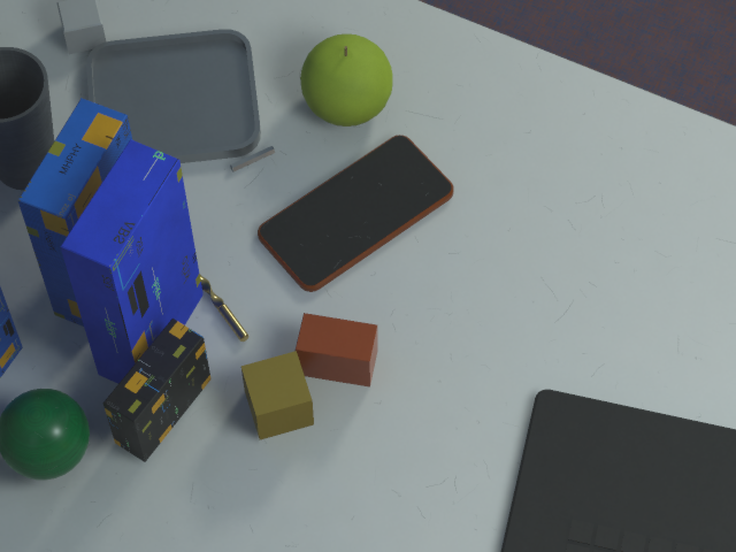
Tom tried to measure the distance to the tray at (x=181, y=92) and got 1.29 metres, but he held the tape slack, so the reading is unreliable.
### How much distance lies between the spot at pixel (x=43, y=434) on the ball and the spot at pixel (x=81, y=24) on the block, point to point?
about 0.39 metres

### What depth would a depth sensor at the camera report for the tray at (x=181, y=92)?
about 1.55 metres

